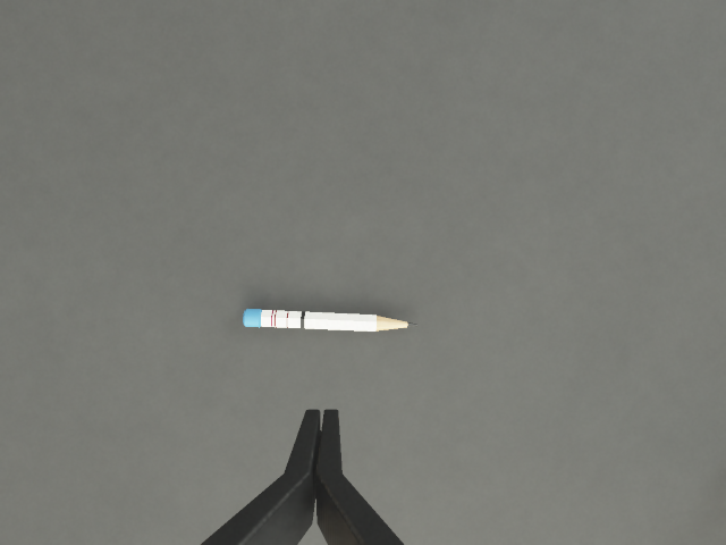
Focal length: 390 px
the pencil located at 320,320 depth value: 7.6 inches
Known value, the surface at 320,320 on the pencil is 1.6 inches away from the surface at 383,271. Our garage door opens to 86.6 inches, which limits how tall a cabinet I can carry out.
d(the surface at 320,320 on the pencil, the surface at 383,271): 1.6 inches
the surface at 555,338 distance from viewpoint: 8.4 inches
